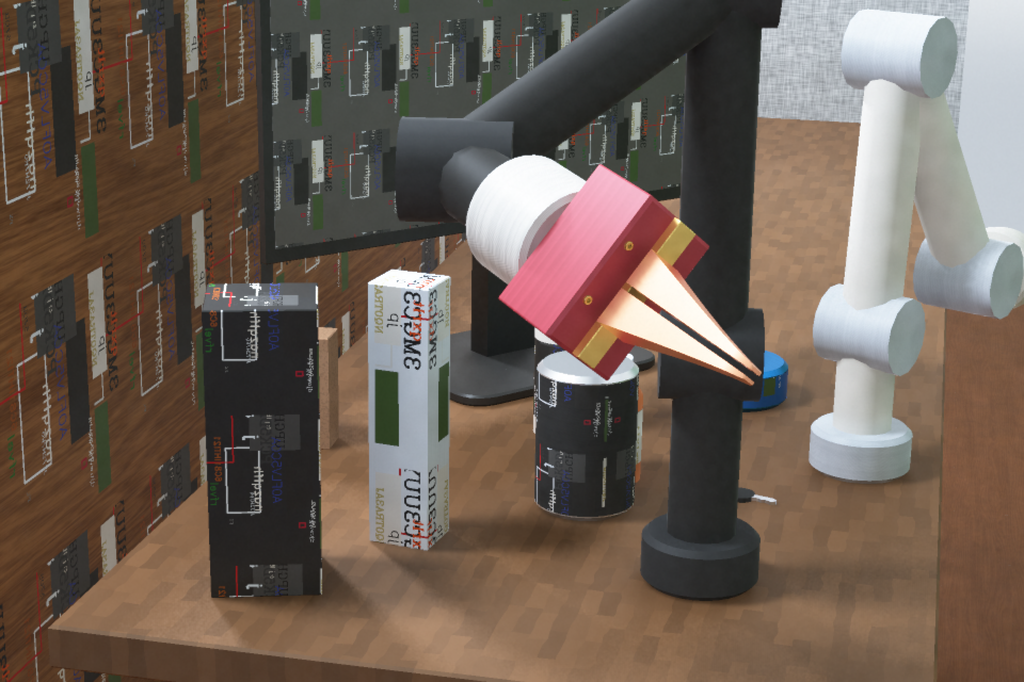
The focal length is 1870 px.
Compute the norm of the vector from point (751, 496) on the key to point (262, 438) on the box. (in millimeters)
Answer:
400 mm.
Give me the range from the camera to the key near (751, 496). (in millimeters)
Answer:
1398 mm.
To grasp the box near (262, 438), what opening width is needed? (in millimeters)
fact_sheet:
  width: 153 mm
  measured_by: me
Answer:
153 mm.
